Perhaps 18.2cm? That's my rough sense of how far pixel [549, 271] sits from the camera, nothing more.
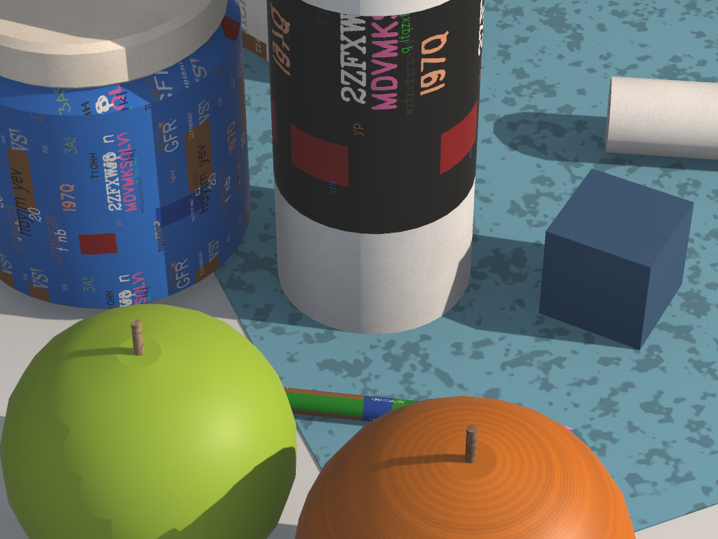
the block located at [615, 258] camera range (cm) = 55.8
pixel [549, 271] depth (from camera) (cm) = 57.4
